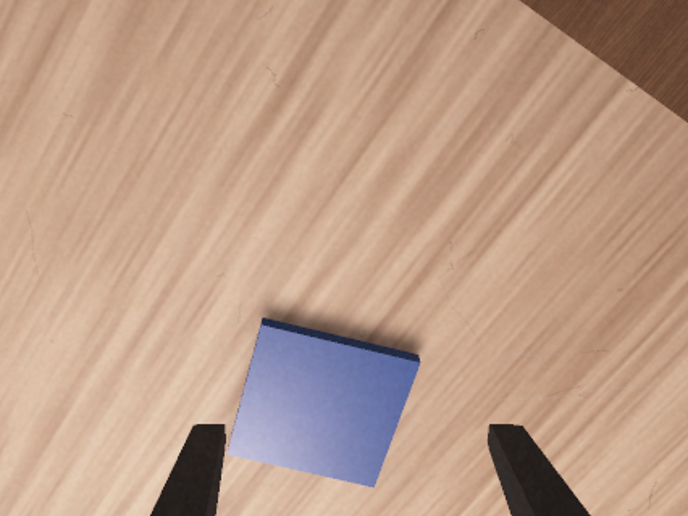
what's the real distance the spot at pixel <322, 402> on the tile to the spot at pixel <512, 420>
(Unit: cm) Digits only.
6.1
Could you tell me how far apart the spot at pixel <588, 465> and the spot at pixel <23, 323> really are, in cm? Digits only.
18.6
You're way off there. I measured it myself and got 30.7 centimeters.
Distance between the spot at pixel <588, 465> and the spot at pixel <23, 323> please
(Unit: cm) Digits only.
30.7
